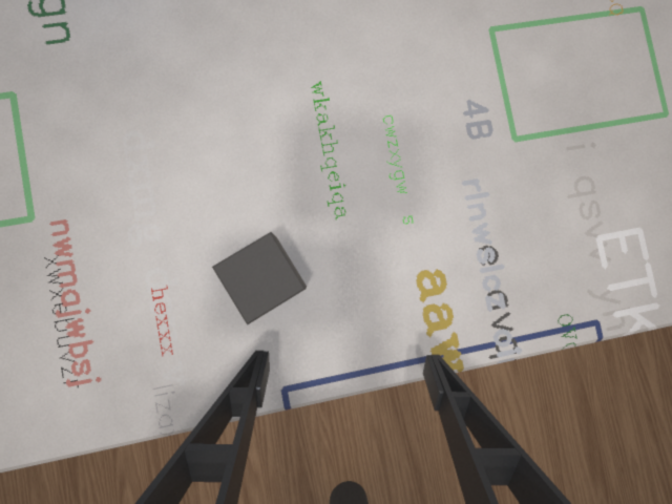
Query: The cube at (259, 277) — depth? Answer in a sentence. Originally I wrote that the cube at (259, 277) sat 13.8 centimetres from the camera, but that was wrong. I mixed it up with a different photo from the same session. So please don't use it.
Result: The z-distance from the camera to the cube at (259, 277) is 12.6 centimetres.
